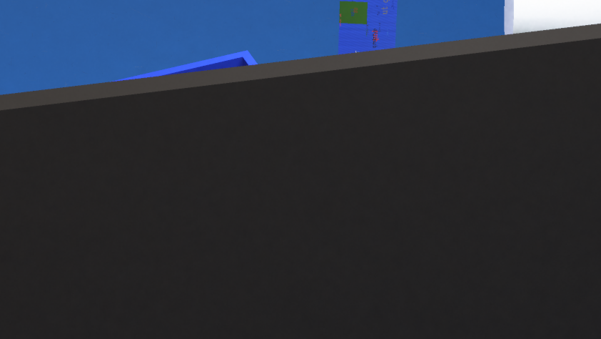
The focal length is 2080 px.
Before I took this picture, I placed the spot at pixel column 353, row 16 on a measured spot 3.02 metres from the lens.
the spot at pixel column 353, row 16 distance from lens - 3.02 metres
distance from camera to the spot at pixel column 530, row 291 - 2.28 metres
